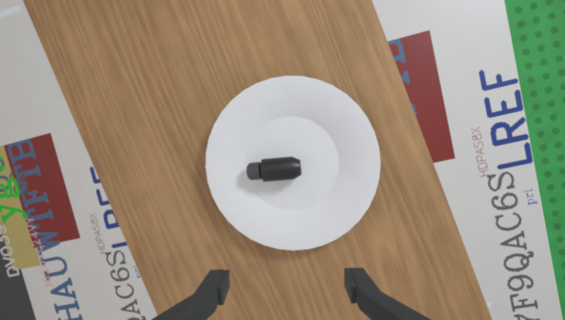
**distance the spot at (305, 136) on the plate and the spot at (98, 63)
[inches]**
~8.5 in

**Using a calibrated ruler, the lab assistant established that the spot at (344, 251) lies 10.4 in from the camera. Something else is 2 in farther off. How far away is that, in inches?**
12.4 in

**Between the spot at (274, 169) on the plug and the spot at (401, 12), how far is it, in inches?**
~6.9 in

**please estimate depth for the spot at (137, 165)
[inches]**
~11 in

